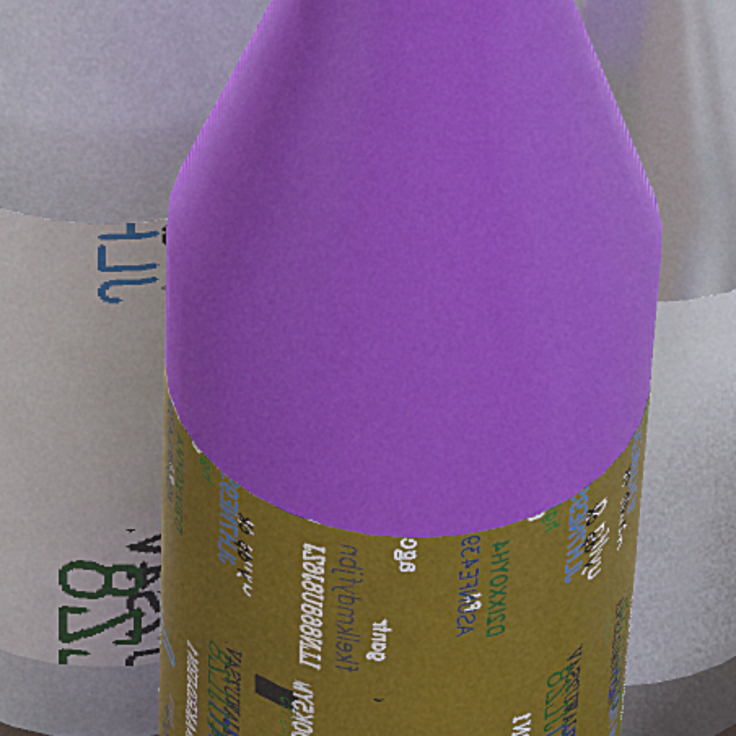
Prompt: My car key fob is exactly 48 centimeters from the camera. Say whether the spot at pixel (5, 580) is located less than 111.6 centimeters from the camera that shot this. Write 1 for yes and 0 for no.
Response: 1

